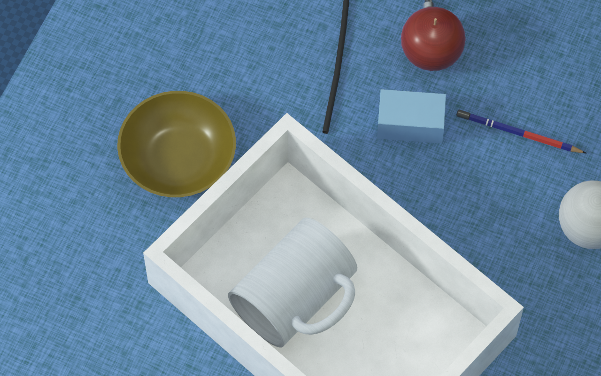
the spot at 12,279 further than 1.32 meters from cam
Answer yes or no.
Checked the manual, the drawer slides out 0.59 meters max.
yes

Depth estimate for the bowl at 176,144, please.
2.16 meters from the camera.

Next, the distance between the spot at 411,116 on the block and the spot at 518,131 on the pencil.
About 0.11 meters, straight-line.

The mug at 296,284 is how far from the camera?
Maybe 2.02 meters.

